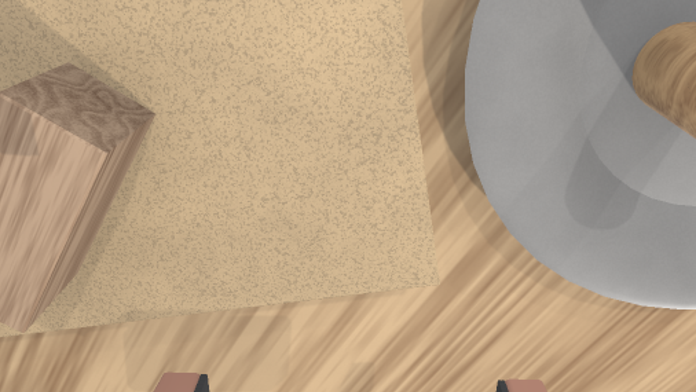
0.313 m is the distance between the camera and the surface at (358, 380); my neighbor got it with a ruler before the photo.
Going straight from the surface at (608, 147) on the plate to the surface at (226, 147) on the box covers 0.163 m.
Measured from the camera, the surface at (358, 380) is 0.313 m away.
